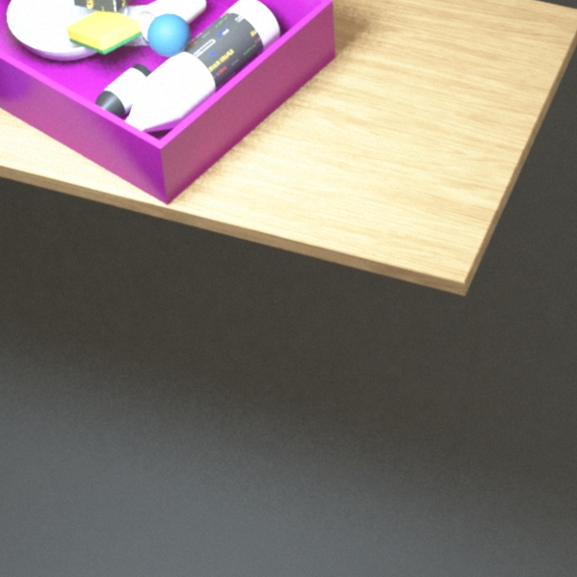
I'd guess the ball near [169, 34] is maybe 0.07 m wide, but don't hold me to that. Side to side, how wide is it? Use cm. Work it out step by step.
Depth ≈ 366.6 cm
Edge pixels: (147, 34), (190, 34)
Span in pixels = 190 − 147 = 43 px
Focal length ≈ 2410 px
Real span = depth × span in pixels ÷ focal length = 366.6 × 43 ÷ 2410 = 6.5 cm
